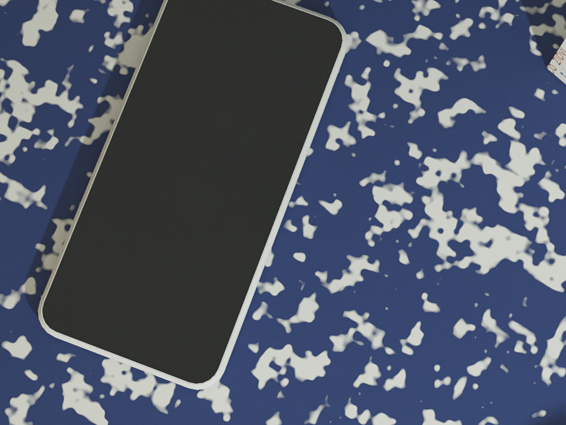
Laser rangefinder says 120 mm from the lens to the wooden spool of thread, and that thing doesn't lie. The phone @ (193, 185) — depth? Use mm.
492 mm.
